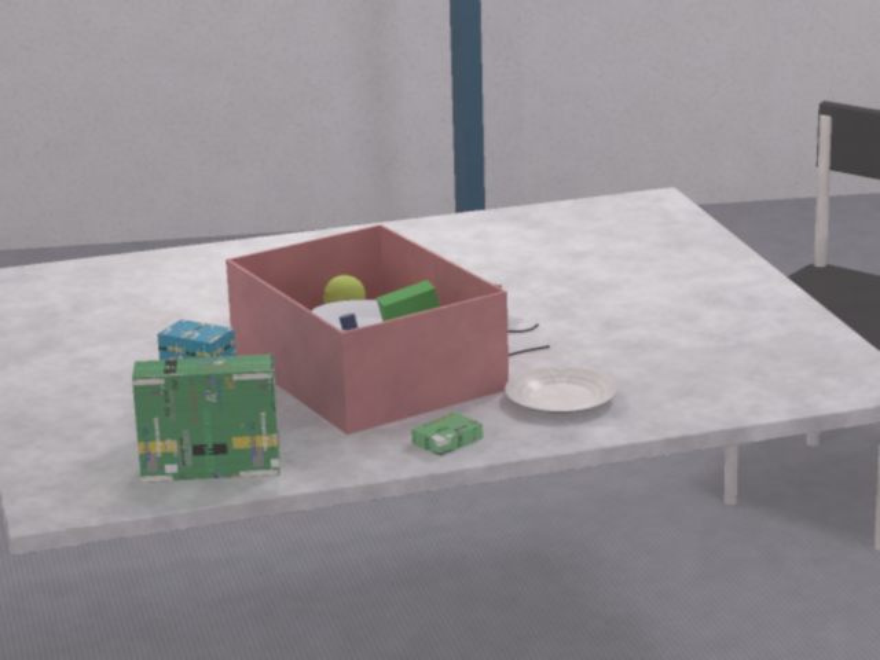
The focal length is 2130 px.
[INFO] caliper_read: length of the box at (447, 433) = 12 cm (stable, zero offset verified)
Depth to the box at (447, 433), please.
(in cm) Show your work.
Actual size = 12.0 cm (as stated)
Edge pixels: (418, 445), (476, 421)
Size in pixels = √((476 - 418)² + (445 - 421)²) = 63 px
Depth = focal length · actual size / size in pixels = 2130 · 12.0 / 63 = 405.7 cm
